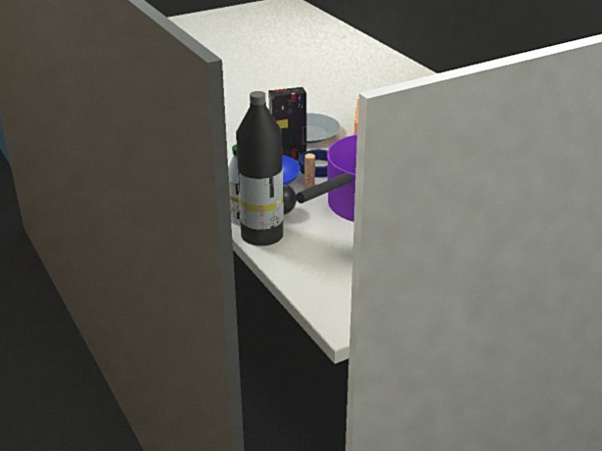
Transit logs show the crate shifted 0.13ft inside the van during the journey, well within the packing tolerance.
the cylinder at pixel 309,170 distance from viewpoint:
6.2ft
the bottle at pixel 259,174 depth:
5.3ft
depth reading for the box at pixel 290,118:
6.4ft
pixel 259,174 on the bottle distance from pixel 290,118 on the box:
1.2ft
